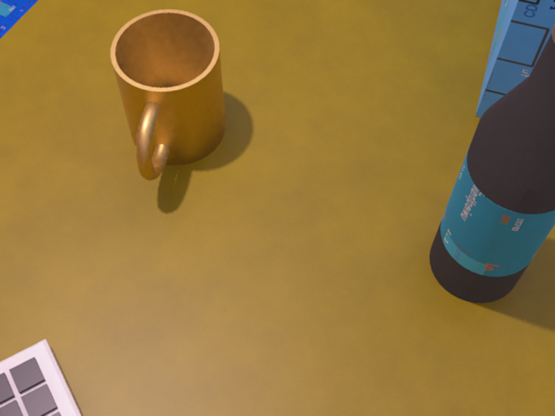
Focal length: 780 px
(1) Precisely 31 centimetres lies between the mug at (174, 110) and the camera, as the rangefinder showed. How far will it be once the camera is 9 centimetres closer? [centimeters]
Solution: That comes to 22 centimetres.
